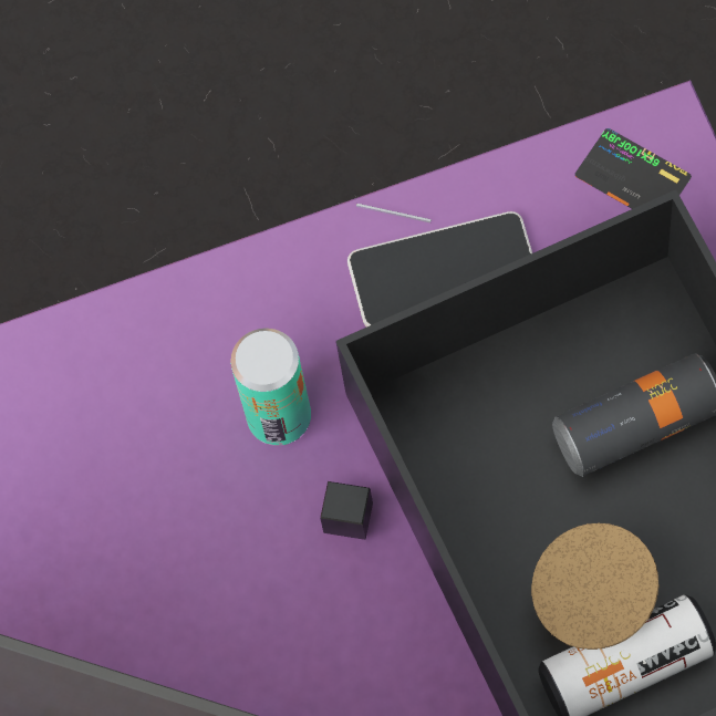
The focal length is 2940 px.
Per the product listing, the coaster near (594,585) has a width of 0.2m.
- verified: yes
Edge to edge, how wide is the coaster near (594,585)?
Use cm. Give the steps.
Real size ≈ 20.0 cm (your figure)
No estimate is needed, so the answer is 20.0 cm.
